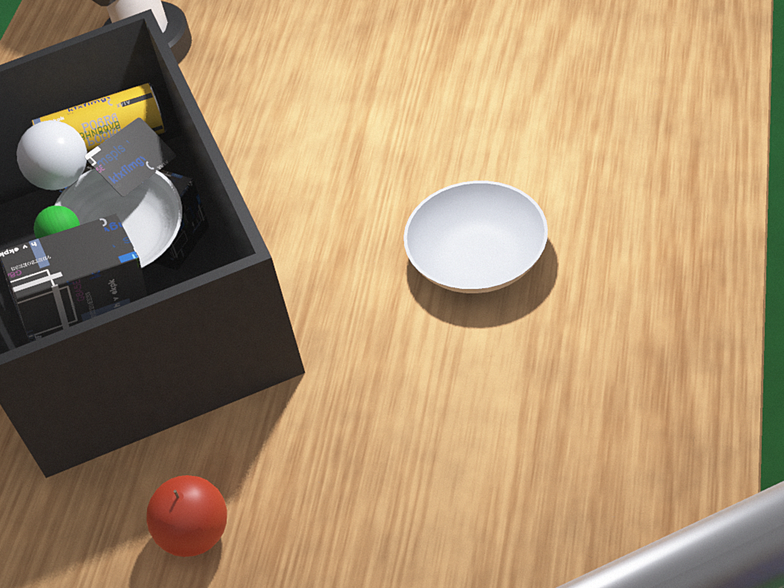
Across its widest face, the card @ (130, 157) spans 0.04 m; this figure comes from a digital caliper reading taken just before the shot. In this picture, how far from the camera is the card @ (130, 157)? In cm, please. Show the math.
Actual size ~ 4.0 cm (your figure)
Endpoints: (113, 135), (147, 178)
Size in pixels = sqrt((147 - 113)**2 + (178 - 135)**2) = 55 px
Focal length ~ 1310 px
Depth = focal length * actual size / size in pixels = 1310 * 4.0 / 55 = 95.3 cm
